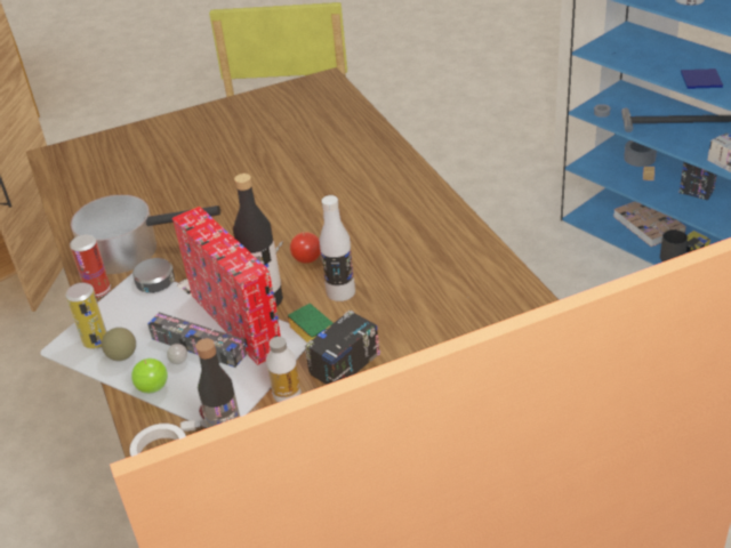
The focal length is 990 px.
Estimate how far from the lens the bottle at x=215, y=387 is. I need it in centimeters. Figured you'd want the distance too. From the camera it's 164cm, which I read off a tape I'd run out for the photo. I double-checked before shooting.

Using the given value, 164cm.

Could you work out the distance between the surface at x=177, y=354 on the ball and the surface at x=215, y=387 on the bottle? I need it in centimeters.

It comes to 28cm.

